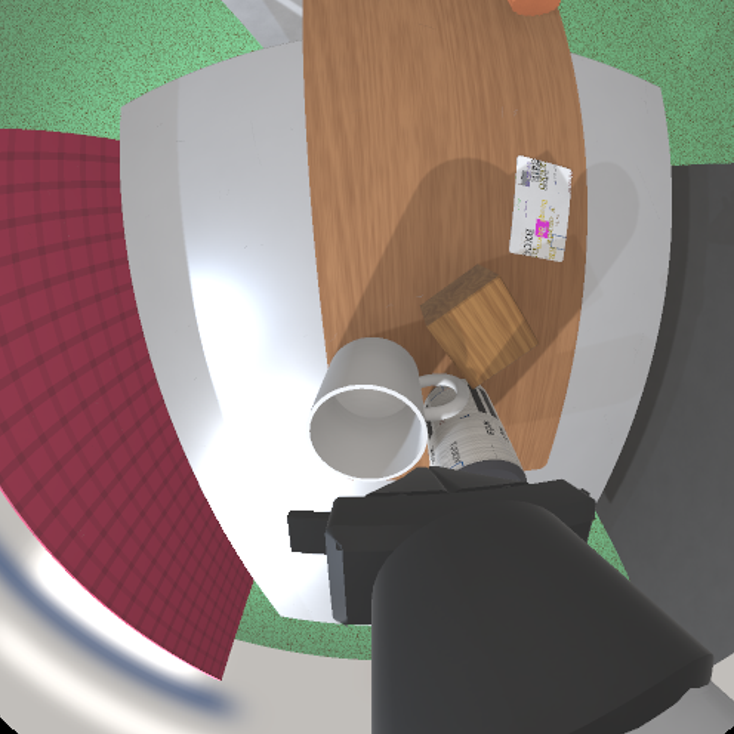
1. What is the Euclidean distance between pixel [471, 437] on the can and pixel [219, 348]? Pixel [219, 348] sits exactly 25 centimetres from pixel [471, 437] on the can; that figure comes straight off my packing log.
25 centimetres
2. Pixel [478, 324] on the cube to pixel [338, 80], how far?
23.3 centimetres
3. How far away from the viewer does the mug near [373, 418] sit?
31.8 centimetres
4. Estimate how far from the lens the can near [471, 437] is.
21.3 centimetres
